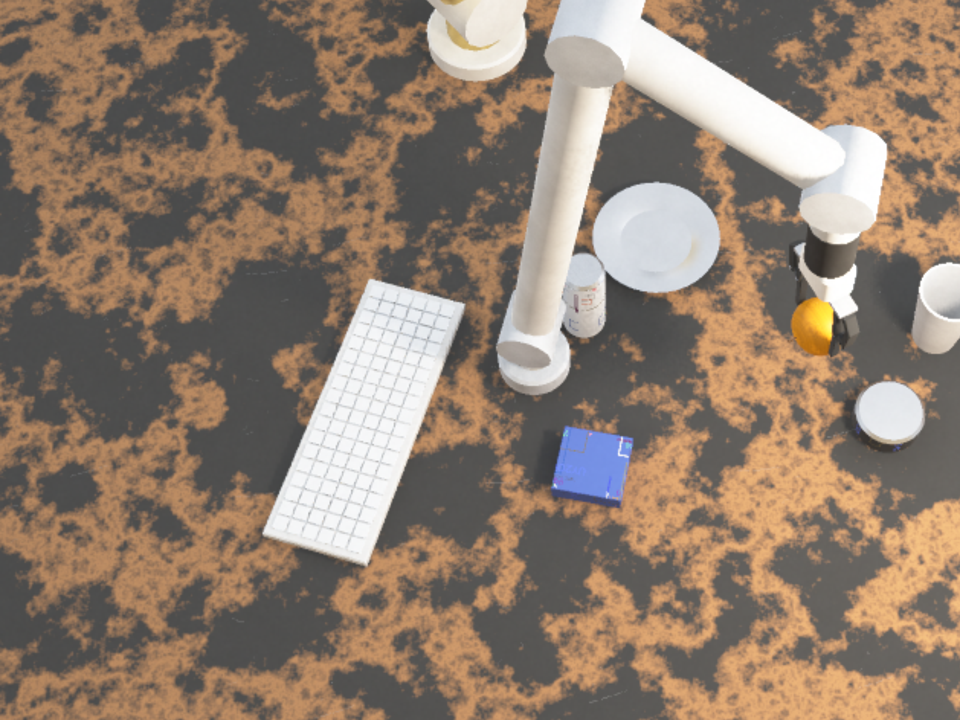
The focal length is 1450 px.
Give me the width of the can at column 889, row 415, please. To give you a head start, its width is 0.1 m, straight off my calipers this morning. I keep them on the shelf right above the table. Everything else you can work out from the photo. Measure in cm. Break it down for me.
Real size = 10.0 cm, as given
No estimate is needed, so the answer is 10.0 cm.
